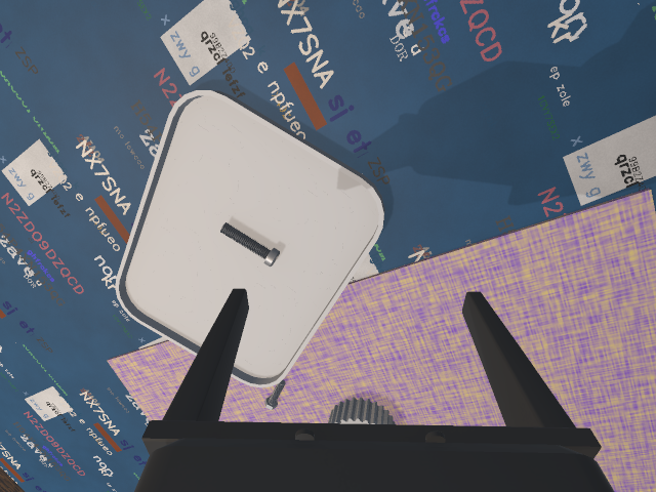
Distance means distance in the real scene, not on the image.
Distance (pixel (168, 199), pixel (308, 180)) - 10 cm
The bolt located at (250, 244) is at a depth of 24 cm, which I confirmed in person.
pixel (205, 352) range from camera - 12.6 cm
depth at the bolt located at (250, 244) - 24 cm
